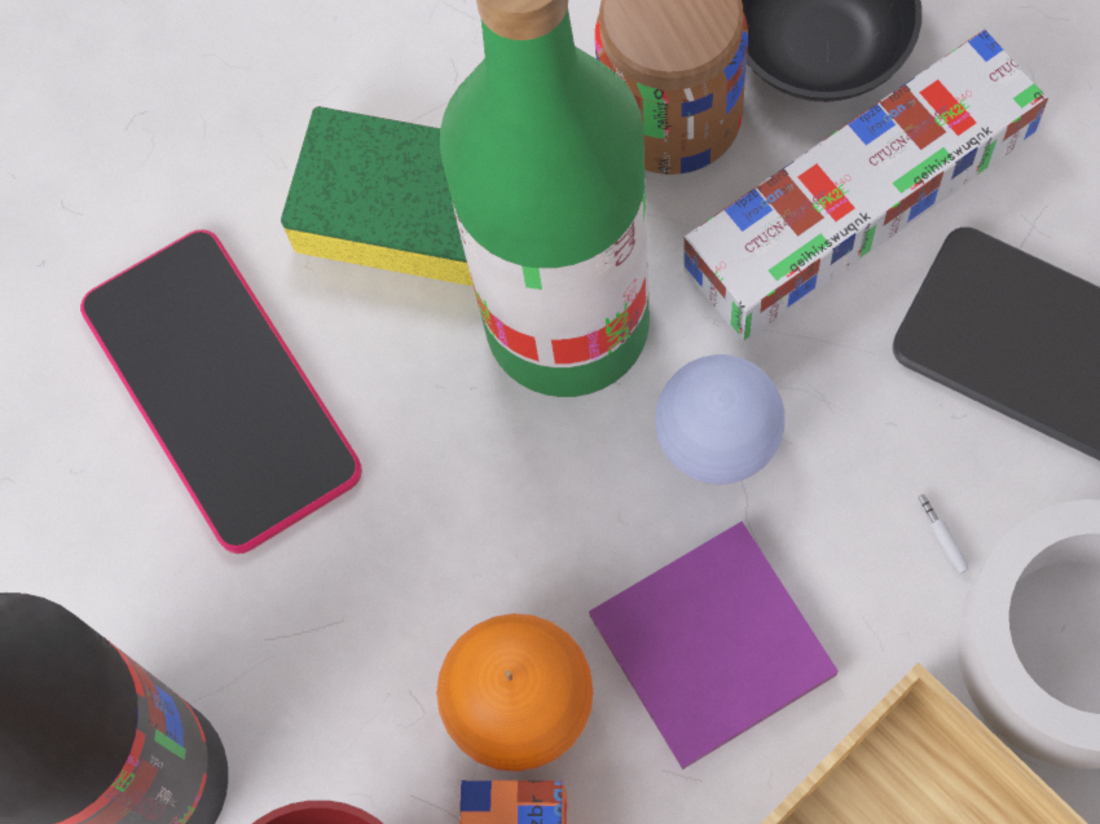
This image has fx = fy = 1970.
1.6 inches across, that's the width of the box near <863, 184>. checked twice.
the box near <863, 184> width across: 1.6 inches
